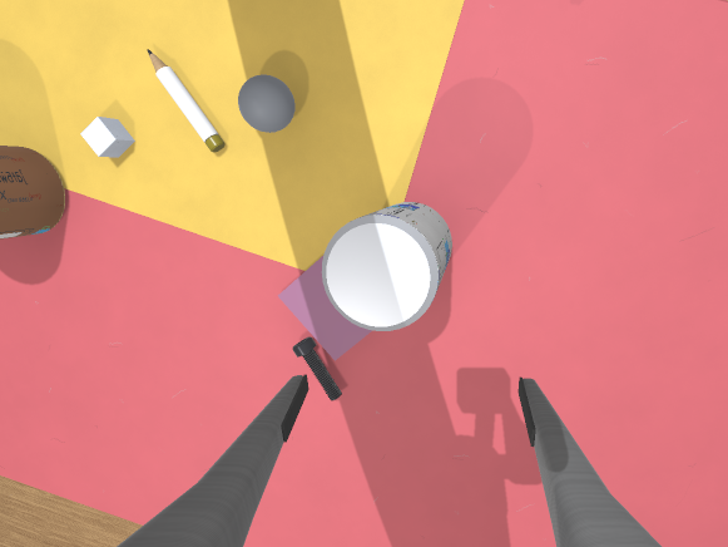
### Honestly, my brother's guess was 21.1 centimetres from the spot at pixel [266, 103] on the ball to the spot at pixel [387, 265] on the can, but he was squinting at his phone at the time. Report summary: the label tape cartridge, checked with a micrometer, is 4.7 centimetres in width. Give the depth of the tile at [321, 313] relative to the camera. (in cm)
39.7

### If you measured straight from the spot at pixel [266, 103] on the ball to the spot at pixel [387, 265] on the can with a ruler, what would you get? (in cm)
16.3

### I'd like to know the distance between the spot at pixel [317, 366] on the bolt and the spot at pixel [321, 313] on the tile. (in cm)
4.6

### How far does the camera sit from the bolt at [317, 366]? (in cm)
40.2

